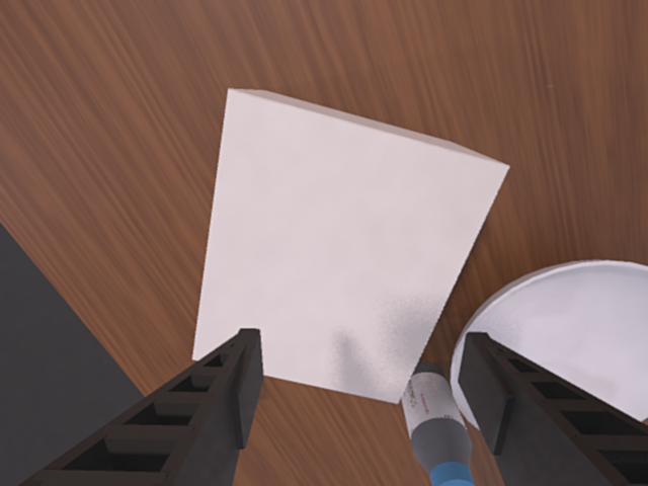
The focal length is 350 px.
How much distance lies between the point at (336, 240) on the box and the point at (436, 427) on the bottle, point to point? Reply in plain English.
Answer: A string stretched from the point at (336, 240) on the box to the point at (436, 427) on the bottle would measure 190 mm.
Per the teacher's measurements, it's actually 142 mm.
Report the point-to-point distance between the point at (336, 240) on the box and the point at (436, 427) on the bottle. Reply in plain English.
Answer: As the crow flies, the point at (336, 240) on the box to the point at (436, 427) on the bottle is 142 mm.
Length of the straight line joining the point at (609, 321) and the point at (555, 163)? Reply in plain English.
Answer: The vector from the point at (609, 321) to the point at (555, 163) has a length of 120 mm.
